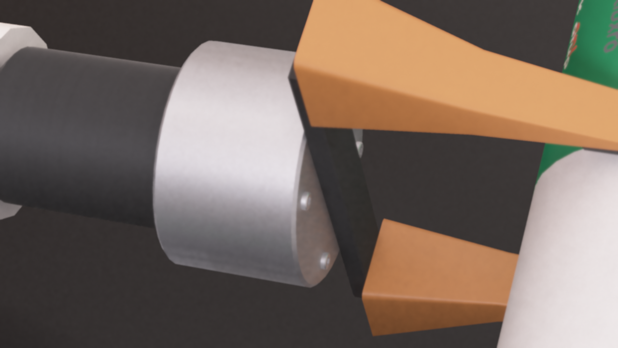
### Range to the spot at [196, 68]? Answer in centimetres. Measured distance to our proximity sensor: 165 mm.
45.4

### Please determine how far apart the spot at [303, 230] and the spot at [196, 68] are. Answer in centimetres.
5.3

